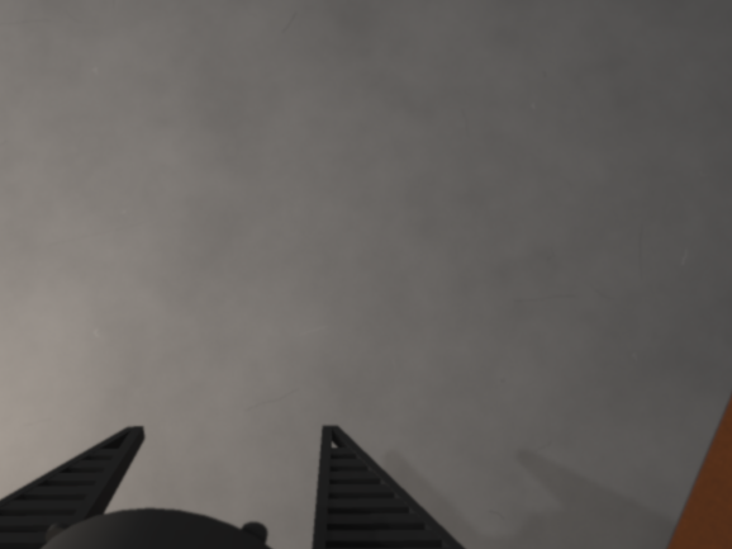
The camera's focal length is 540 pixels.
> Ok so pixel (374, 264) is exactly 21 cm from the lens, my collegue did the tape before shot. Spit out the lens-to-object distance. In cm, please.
21
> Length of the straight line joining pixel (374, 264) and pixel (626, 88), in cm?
12.8
